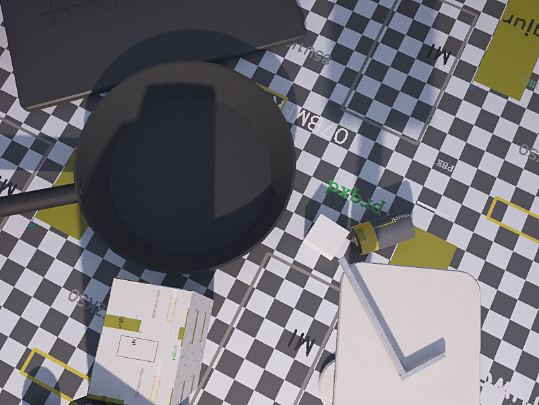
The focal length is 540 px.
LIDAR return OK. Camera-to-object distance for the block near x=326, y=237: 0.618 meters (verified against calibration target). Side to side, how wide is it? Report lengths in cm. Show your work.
Depth = 61.8 cm (as stated)
Edges: (312, 228), (340, 246)
Size in the image = √((340 - 312)² + (246 - 228)²) = 33 px
Actual size = depth × size in the image / focal length = 61.8 × 33 / 540 = 3.8 cm
